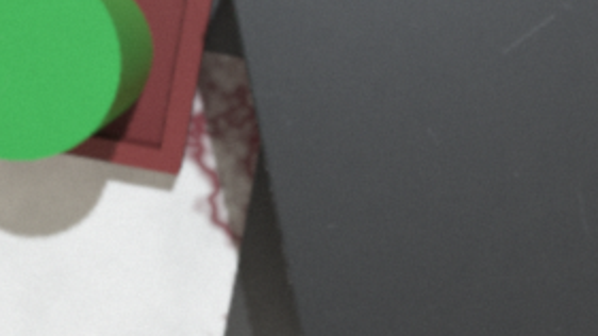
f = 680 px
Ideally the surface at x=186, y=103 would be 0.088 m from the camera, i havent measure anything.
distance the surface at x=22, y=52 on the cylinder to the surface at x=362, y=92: 0.083 m
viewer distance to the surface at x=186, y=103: 0.209 m
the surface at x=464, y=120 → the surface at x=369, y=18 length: 0.038 m
